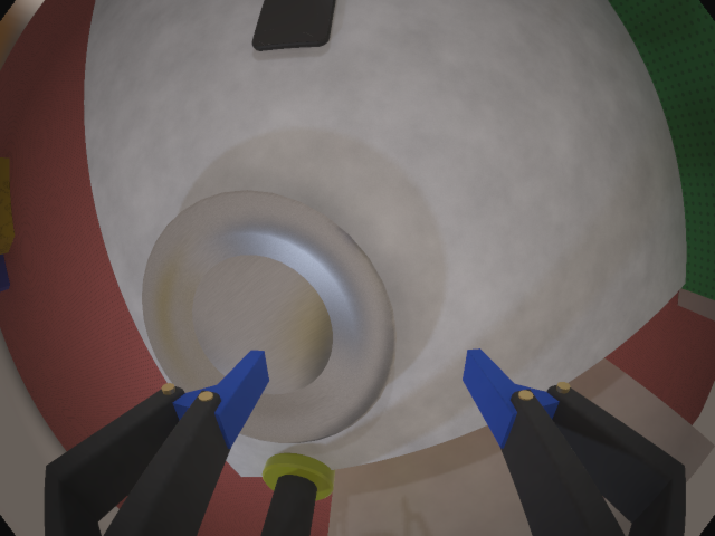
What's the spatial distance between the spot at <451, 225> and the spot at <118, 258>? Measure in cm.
Around 34.1 cm, point to point.

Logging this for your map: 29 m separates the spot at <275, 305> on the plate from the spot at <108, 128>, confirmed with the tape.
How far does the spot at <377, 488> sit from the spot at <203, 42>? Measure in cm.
I'd say 82.2 cm.

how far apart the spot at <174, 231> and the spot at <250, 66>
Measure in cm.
16 cm or so.

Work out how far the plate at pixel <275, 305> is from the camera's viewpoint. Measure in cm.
Roughly 21.8 cm.

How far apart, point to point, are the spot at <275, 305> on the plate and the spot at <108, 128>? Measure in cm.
29 m can't be right. It looks like about 29.3 cm.

